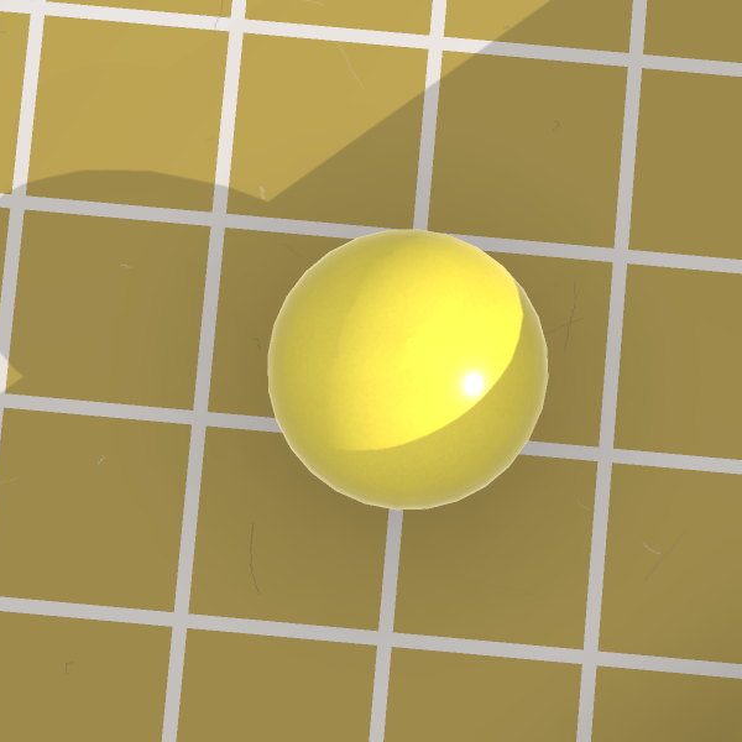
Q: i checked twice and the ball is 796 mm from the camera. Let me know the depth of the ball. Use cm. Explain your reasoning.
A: Distance from the camera ≈ 79.6 cm (given)
Answer: 79.6 cm
